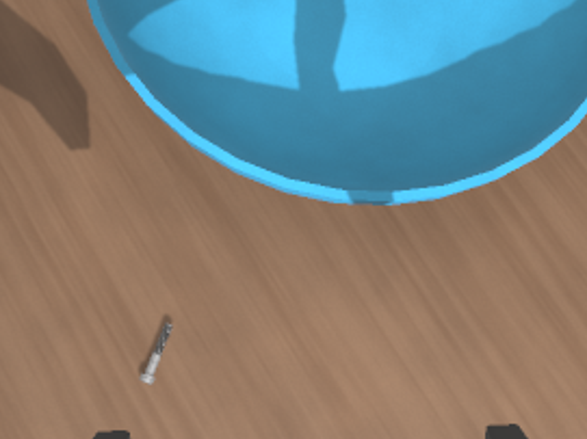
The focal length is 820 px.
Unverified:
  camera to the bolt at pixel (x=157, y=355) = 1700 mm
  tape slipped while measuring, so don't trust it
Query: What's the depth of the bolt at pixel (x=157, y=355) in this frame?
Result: The depth is 269 mm.
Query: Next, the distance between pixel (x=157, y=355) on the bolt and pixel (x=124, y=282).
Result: approx 28 mm
